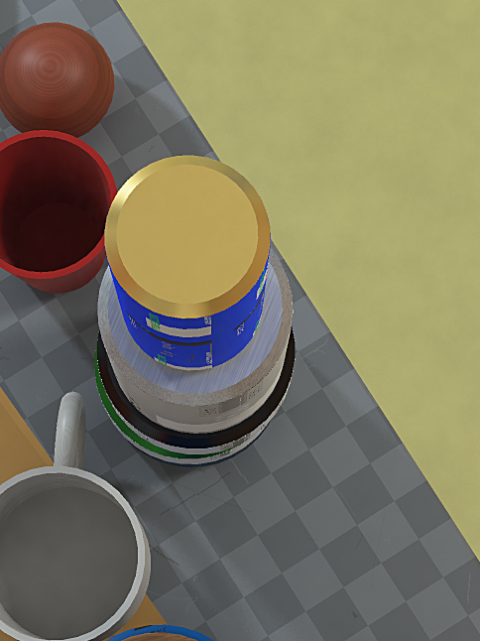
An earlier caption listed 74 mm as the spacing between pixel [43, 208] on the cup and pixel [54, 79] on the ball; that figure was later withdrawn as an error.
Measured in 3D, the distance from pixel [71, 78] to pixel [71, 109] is 14 mm.
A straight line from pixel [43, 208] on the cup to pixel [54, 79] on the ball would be 72 mm long.
